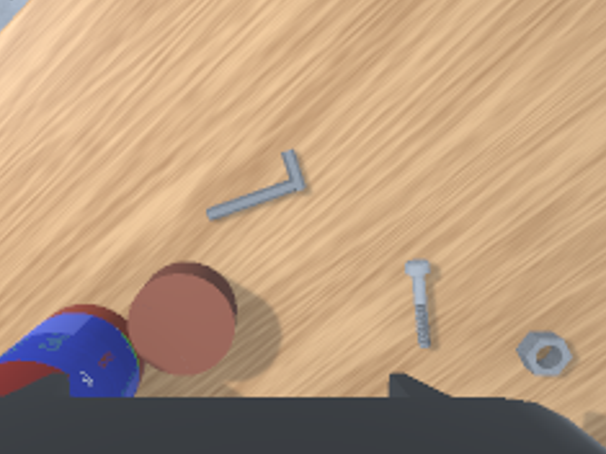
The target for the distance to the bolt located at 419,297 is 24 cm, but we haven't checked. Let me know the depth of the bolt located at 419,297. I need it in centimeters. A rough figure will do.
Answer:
25 cm
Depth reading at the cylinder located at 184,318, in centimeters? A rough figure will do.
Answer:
22 cm
